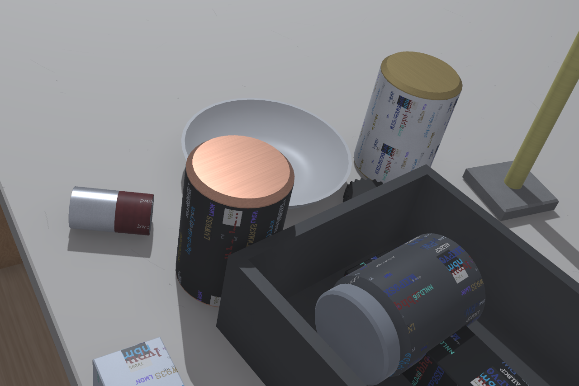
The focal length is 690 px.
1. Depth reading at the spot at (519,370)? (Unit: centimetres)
51.1 cm
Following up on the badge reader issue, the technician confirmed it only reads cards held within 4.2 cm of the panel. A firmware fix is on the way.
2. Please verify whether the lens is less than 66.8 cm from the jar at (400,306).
yep
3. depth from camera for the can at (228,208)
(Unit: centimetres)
44 cm
